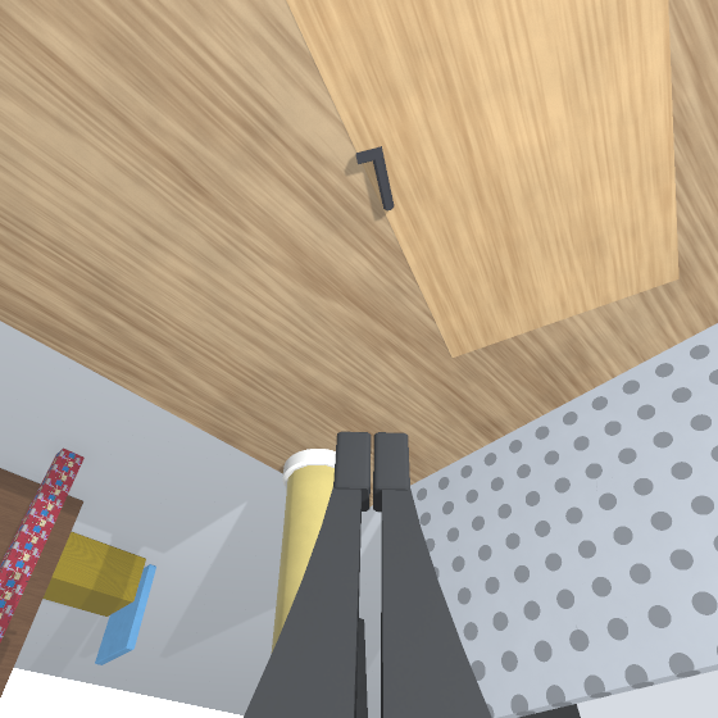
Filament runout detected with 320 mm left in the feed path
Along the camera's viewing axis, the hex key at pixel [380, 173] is 393 mm out.
